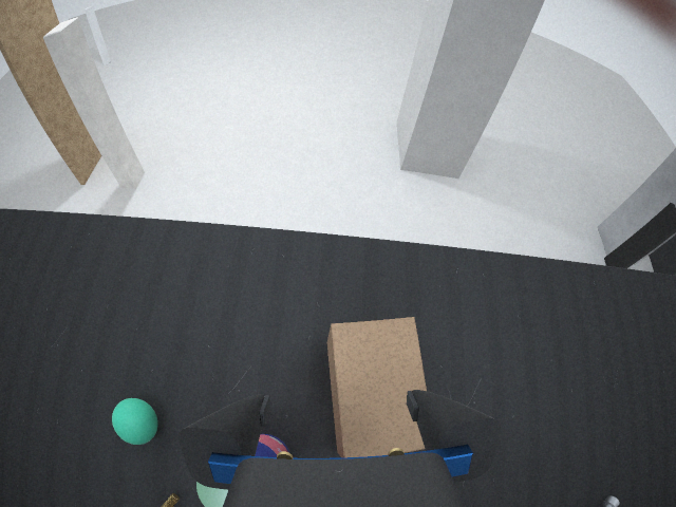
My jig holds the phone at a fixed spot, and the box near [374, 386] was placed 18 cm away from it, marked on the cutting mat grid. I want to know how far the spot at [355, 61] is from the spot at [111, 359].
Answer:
Around 211.9 cm.
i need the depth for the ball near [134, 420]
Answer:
Around 16.9 cm.
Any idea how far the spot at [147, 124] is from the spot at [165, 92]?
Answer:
Around 30.2 cm.
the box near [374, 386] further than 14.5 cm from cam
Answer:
Yes.
